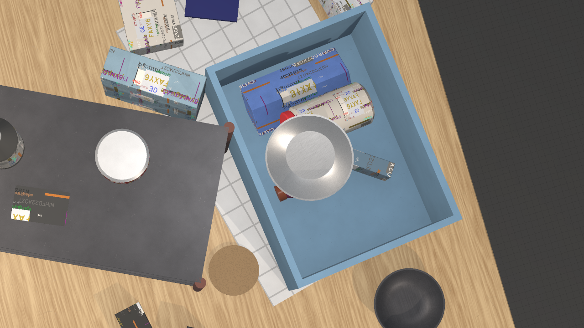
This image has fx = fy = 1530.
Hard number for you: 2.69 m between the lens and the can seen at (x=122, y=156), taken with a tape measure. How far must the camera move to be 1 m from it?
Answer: 1.69 m
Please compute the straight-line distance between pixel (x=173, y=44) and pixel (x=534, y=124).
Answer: approx. 1.3 m
